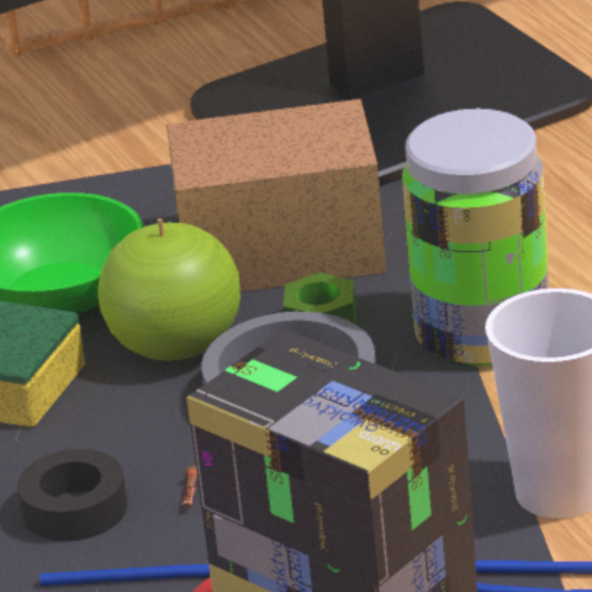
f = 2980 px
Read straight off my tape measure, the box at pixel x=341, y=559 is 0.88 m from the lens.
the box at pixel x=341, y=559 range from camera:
0.88 m
